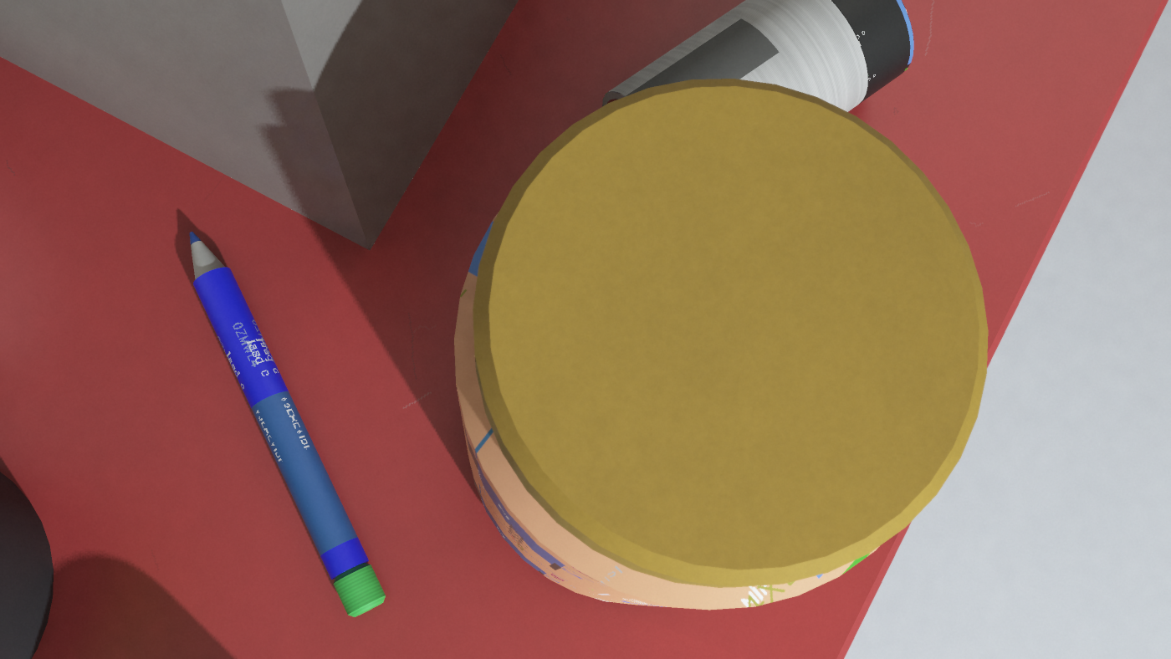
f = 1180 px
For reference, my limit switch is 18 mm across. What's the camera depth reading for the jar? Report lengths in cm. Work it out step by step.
Actual span ≈ 7.1 cm
Edge pixels: (454, 344), (987, 344)
Apparent span = 987 - 454 = 533 px
Depth = focal length × actual span / apparent span = 1180 × 7.1 / 533 = 15.7 cm
